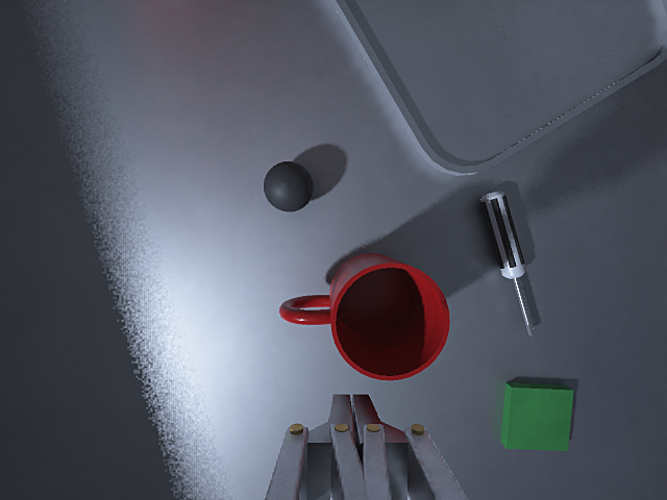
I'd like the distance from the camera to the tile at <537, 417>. The z-distance from the camera to the tile at <537, 417> is 300 mm.
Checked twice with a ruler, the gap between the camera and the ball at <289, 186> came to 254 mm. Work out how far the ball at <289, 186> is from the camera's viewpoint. Measured from the camera, the ball at <289, 186> is 254 mm away.
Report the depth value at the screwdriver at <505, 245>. The camera sees the screwdriver at <505, 245> at a depth of 281 mm.
